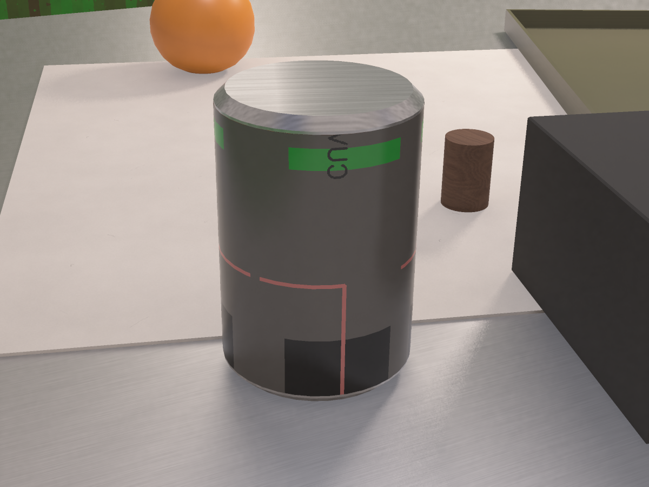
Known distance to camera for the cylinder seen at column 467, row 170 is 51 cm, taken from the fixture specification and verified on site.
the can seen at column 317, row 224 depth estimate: 33 cm
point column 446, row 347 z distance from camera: 40 cm
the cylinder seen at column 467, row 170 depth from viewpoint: 51 cm
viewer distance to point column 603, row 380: 37 cm
